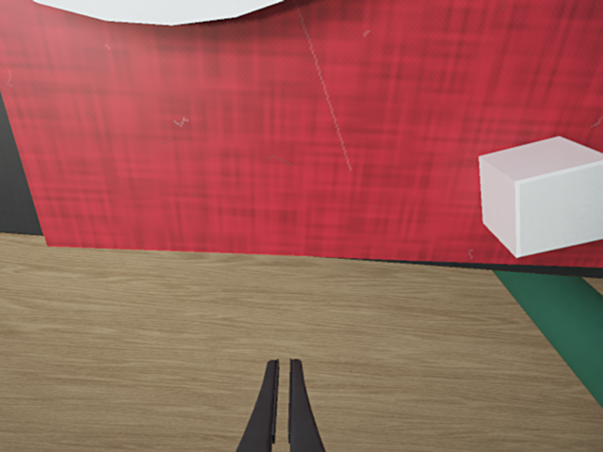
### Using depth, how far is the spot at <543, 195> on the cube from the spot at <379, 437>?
126.9 cm.

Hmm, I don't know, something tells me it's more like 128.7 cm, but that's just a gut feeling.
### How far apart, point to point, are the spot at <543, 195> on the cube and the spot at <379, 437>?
126.9 cm.

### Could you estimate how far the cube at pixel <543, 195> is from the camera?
13.5 cm.

